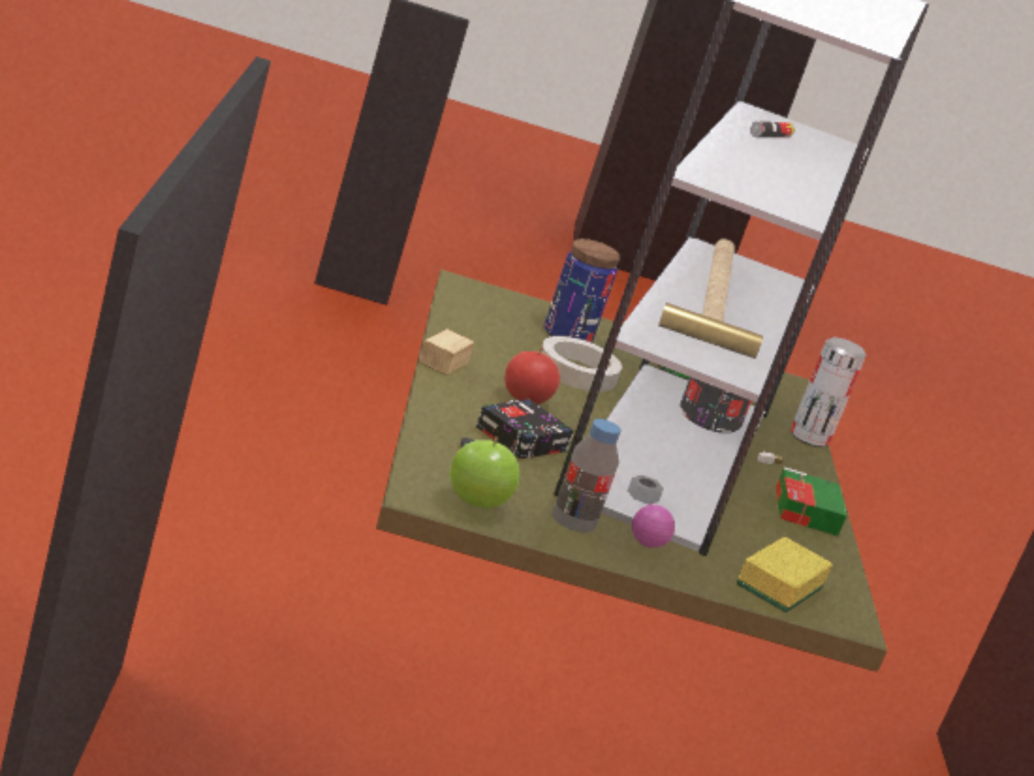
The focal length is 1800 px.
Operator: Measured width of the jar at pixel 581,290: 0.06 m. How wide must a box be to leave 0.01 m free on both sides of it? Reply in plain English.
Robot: Going by the figure you gave, it's 0.08 m.
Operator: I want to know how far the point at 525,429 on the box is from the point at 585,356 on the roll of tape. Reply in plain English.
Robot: The Euclidean distance from the point at 525,429 on the box to the point at 585,356 on the roll of tape measures 0.31 m.
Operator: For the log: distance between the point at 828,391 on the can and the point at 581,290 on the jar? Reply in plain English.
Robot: The 3D distance between the point at 828,391 on the can and the point at 581,290 on the jar comes to 0.32 m.
